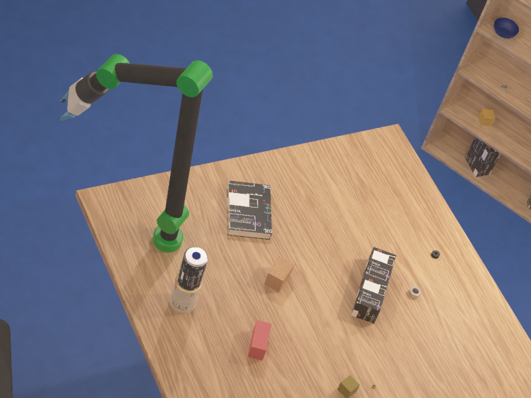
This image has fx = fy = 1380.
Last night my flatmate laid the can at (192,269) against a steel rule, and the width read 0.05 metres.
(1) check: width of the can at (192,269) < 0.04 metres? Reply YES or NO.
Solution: NO.
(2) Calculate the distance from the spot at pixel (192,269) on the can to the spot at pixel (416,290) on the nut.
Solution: 0.6 metres.
